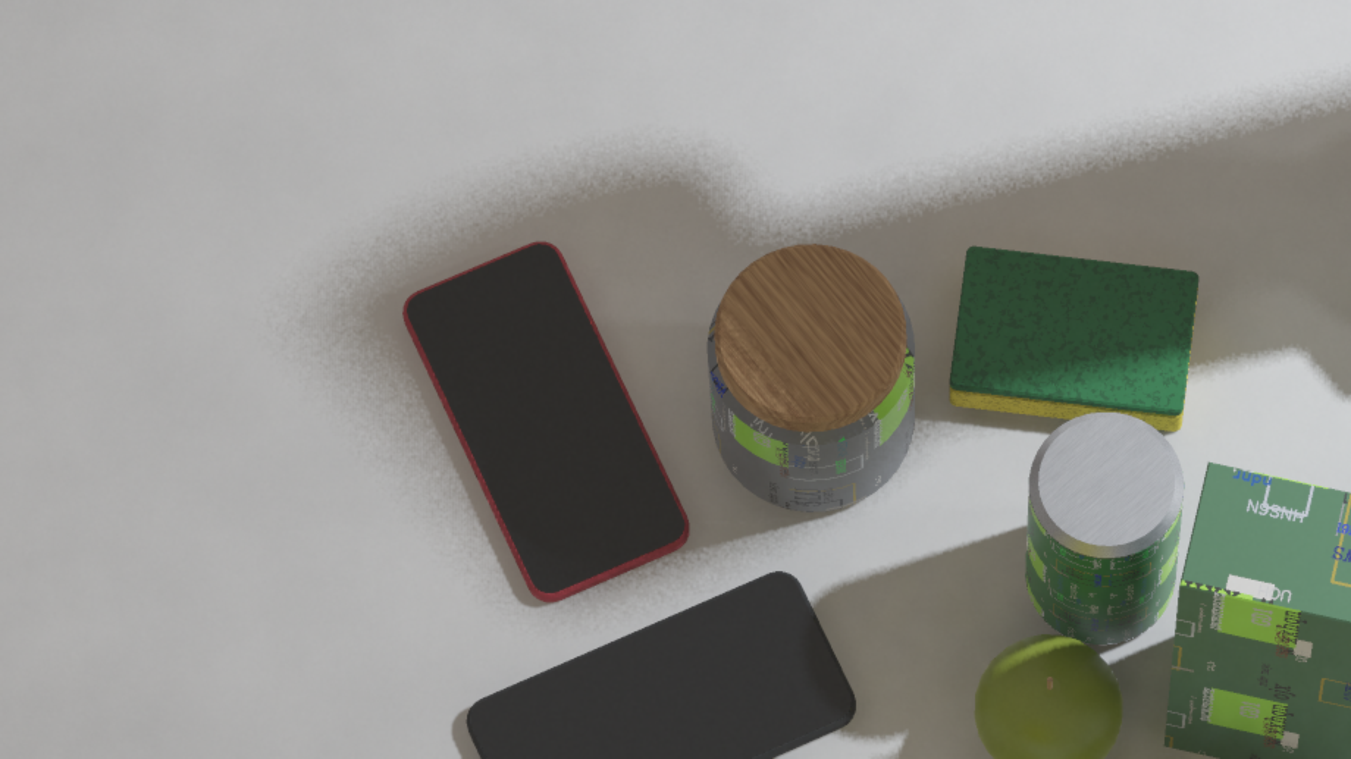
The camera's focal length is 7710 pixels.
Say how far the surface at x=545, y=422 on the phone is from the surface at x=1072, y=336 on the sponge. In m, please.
My estimate is 0.24 m.
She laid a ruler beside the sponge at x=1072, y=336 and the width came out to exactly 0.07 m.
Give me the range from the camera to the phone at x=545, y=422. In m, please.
The depth is 3.31 m.
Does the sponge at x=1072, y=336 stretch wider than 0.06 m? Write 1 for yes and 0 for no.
1
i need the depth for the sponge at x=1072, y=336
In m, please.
The depth is 3.3 m.
